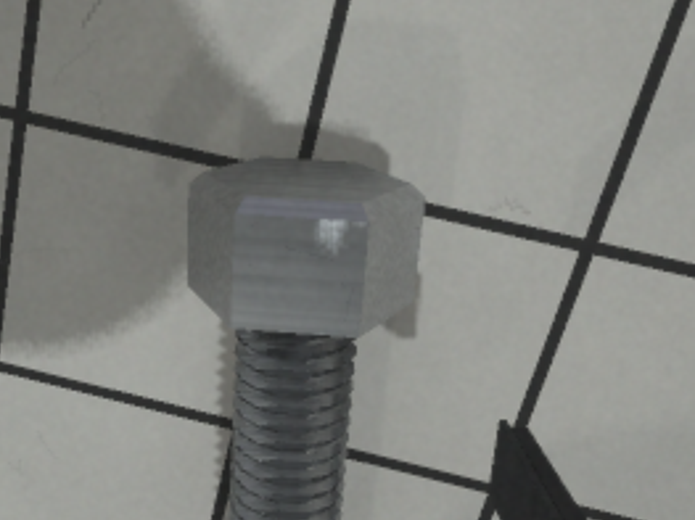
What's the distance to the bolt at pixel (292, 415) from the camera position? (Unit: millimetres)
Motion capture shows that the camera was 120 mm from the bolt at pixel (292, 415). 120 mm
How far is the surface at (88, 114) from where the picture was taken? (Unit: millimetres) 126 mm
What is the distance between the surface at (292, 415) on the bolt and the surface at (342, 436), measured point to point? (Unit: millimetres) 13 mm
